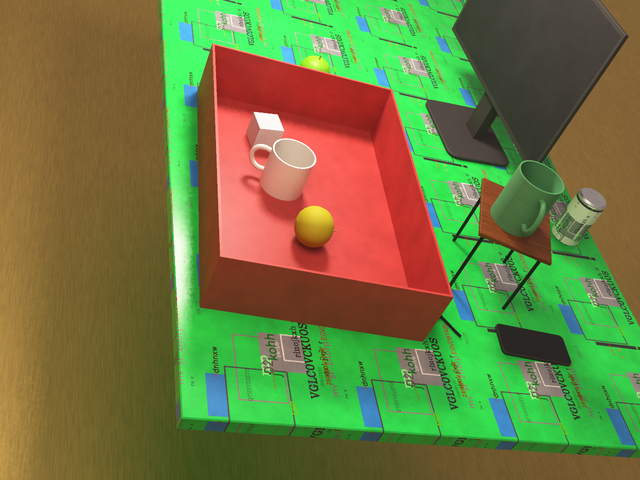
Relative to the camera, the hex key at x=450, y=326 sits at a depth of 1.53 meters.
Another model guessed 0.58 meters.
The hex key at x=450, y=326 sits 1.53 meters from the camera.
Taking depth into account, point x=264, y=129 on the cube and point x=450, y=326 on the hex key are 0.53 meters apart.
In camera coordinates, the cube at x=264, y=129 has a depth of 1.67 meters.
